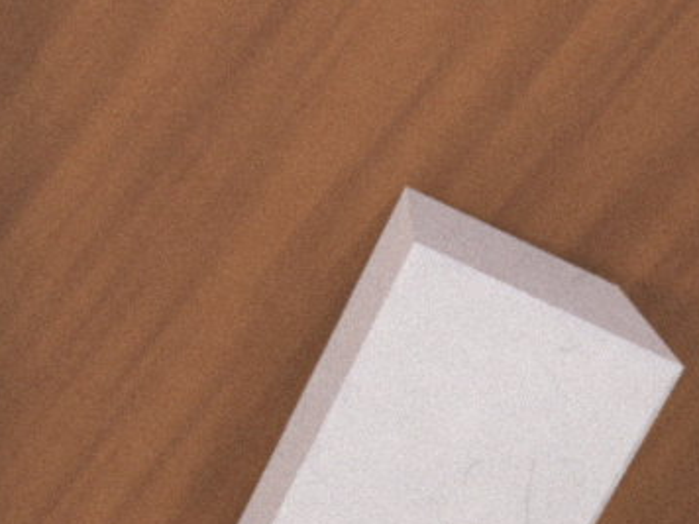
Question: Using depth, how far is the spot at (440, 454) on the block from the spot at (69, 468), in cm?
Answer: I'd say 8 cm.

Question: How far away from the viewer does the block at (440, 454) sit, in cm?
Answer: 14 cm.

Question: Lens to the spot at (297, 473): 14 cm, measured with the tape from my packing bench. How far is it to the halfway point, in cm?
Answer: Going by the figure you gave, it's 7 cm.

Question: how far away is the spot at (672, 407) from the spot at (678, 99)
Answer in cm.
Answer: It comes to 5 cm.

